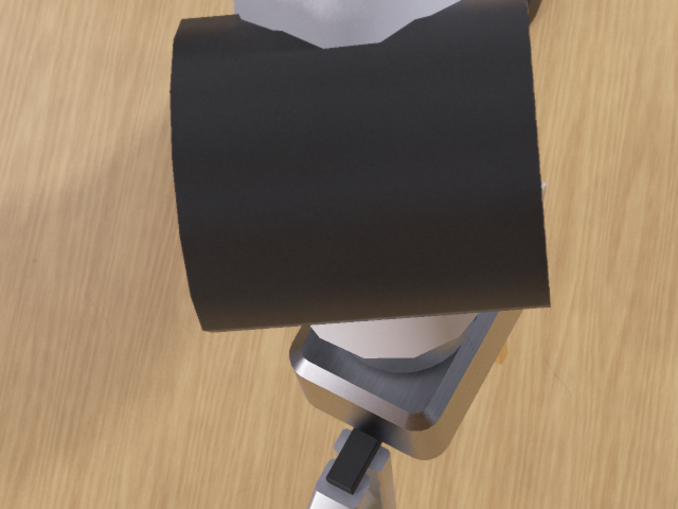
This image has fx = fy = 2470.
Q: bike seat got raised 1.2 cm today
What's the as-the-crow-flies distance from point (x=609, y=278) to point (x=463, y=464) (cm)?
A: 11.2 cm
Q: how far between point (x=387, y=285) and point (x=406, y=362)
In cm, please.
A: 11.7 cm
